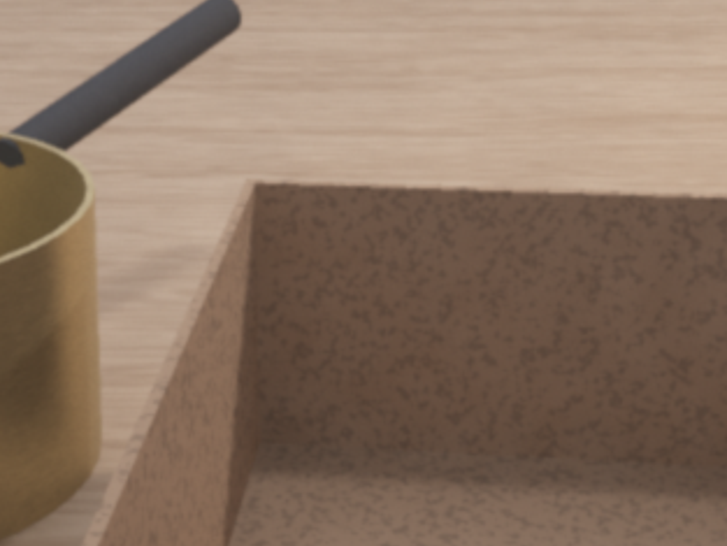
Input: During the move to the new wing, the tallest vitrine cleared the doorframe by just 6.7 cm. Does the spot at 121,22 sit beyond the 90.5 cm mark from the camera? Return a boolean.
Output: True
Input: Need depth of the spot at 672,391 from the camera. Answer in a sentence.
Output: The spot at 672,391 has a depth from the camera of 69.4 cm.
